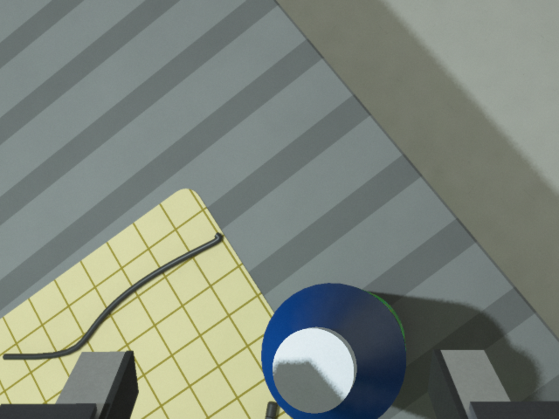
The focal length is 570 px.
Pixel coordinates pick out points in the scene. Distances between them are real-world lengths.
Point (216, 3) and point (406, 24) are 35.4 in apart.
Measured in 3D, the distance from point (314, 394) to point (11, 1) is 18 in.
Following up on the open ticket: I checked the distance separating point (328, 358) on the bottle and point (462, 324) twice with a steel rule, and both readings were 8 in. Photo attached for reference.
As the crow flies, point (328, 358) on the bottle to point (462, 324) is 8 in.
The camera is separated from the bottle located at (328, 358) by 8.1 in.
